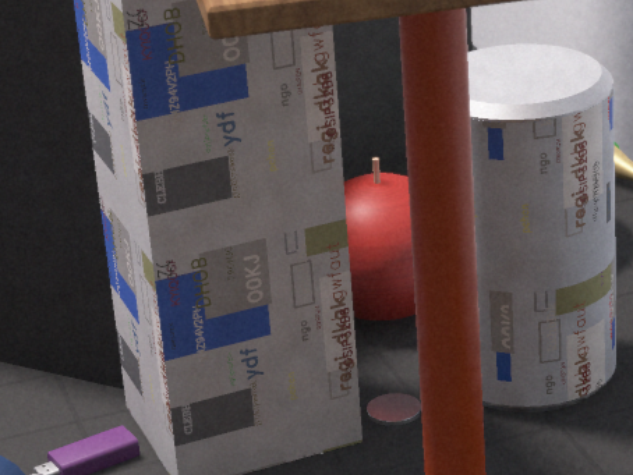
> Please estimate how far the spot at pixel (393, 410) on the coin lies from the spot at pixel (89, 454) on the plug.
11.3 centimetres
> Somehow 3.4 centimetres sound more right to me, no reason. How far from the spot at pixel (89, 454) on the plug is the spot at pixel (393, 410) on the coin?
11.3 centimetres
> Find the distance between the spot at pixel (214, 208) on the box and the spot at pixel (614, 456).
16.8 centimetres
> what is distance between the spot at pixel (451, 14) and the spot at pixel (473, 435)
13.5 centimetres
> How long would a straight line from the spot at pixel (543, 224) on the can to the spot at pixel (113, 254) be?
15.3 centimetres
